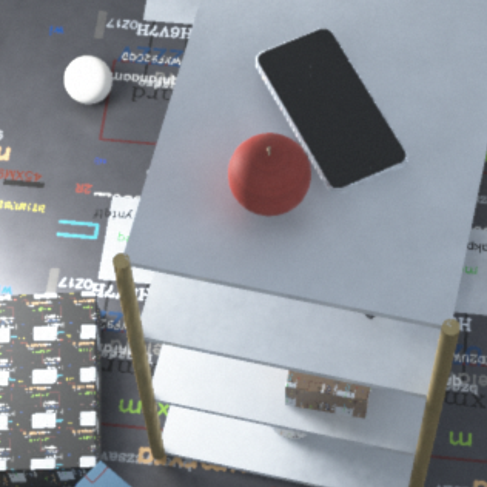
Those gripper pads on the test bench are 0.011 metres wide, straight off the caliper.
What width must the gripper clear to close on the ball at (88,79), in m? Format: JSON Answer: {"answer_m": 0.05}
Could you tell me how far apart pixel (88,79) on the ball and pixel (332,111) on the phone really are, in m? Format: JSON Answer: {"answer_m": 0.58}
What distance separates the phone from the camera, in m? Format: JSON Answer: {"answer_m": 1.39}
